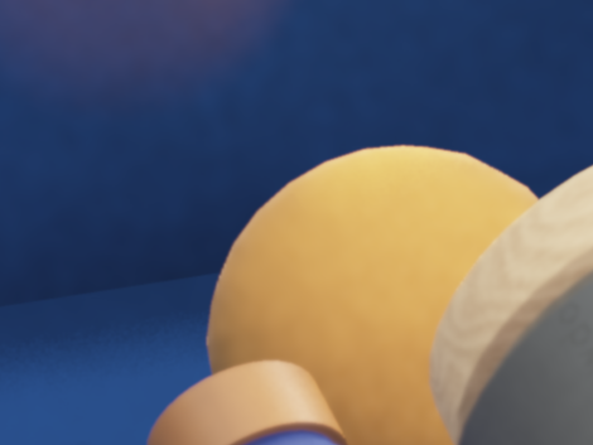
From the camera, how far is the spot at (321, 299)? roughly 50.6 cm
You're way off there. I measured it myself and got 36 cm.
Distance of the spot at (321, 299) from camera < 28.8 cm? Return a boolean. false
